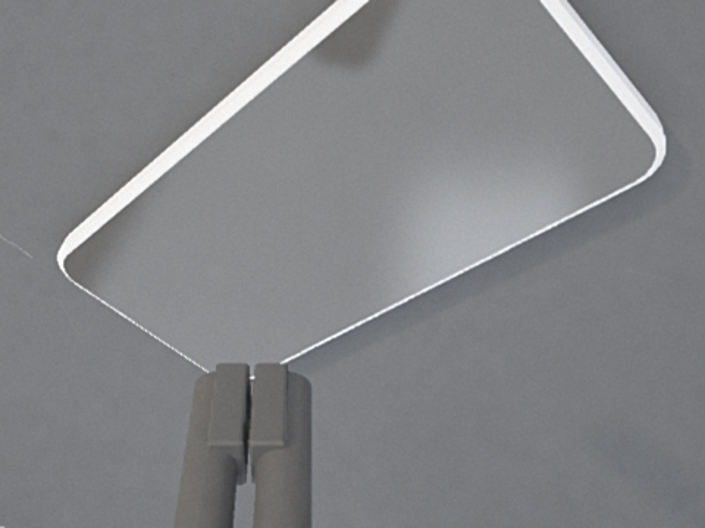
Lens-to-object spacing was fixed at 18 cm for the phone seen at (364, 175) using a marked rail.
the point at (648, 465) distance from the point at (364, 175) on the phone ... 16 cm
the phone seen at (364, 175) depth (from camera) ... 18 cm
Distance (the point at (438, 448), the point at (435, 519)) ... 6 cm
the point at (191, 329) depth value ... 23 cm
